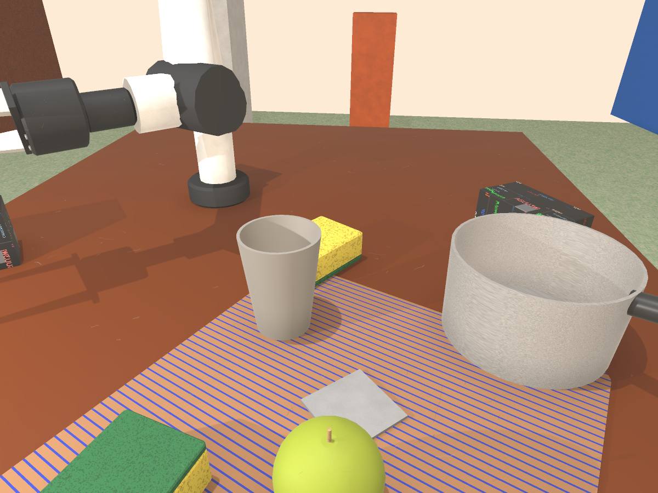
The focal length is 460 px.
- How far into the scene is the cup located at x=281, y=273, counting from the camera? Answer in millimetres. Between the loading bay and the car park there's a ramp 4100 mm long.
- 411 mm.
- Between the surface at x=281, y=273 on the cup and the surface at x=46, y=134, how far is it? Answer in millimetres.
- 261 mm.
